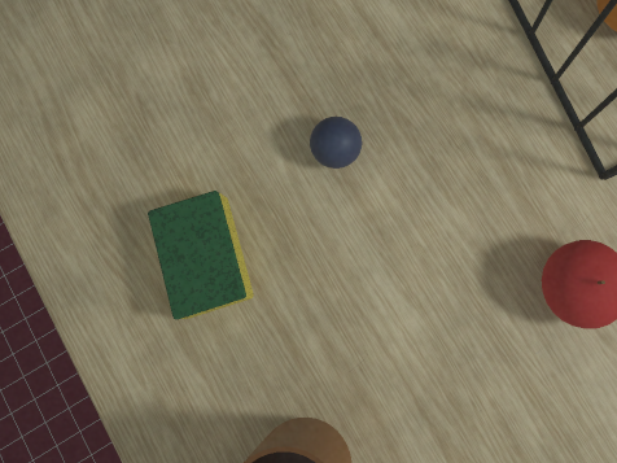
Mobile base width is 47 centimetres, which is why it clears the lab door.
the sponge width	6 centimetres
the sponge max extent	8.7 centimetres
